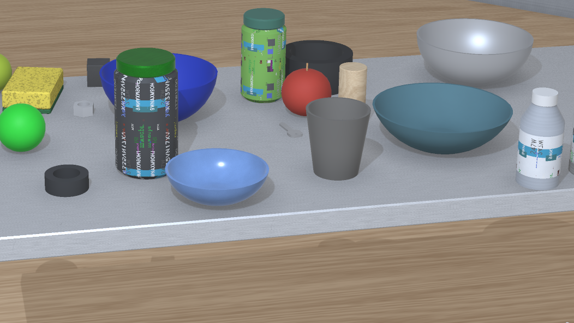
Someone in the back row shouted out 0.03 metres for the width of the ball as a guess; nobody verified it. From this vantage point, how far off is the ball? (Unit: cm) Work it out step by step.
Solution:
Actual size ≈ 5.9 cm
Endpoints: (3, 144), (38, 110)
Apparent size = sqrt((38 - 3)^2 + (144 - 110)^2) = 49 px
Focal length ≈ 1420 px
Distance from the camera = focal length * actual size / apparent size = 1420 * 5.9 / 49 = 171.0 cm
